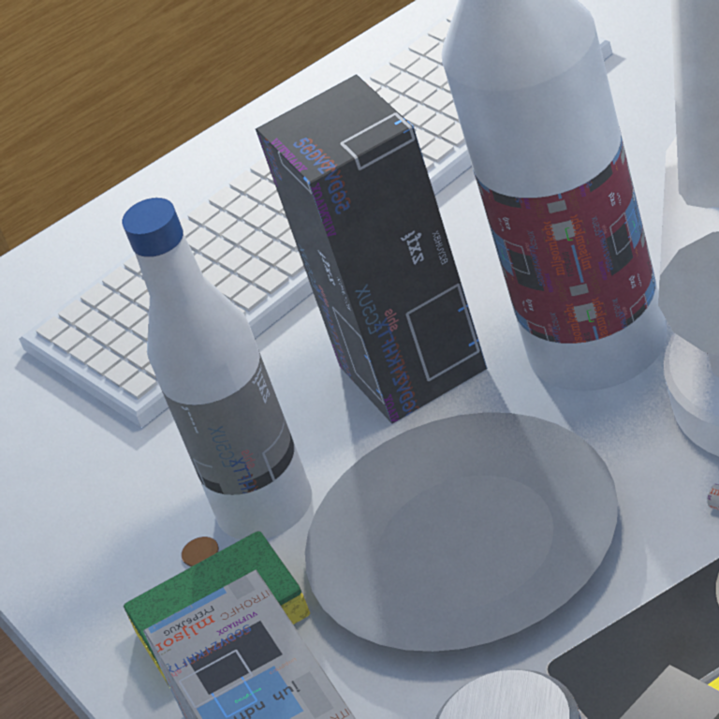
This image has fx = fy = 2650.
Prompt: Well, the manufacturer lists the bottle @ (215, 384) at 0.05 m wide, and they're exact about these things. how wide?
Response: 0.05 m

